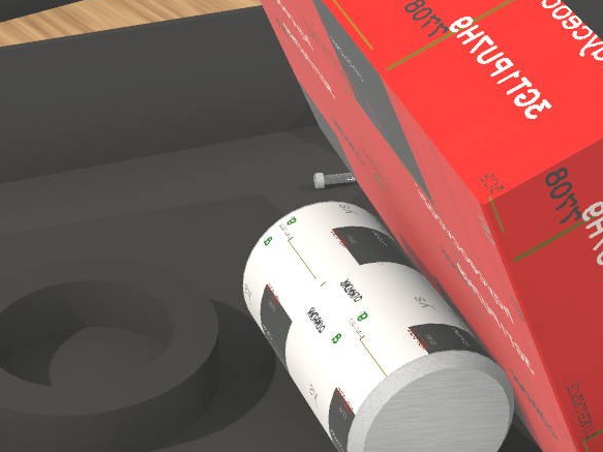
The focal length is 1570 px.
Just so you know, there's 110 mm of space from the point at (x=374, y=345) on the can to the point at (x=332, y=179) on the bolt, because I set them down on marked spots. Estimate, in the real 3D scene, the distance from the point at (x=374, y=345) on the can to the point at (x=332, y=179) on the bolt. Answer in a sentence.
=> The vector from the point at (x=374, y=345) on the can to the point at (x=332, y=179) on the bolt has a length of 110 mm.
